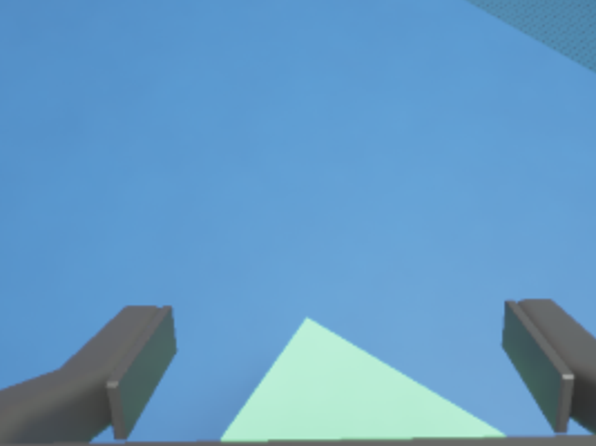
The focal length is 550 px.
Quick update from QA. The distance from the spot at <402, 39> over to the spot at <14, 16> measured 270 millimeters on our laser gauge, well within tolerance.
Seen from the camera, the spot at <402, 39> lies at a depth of 365 millimeters.
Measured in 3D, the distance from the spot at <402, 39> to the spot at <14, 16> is 270 millimeters.
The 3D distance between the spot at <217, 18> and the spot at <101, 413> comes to 349 millimeters.
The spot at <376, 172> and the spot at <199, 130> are 108 millimeters apart.
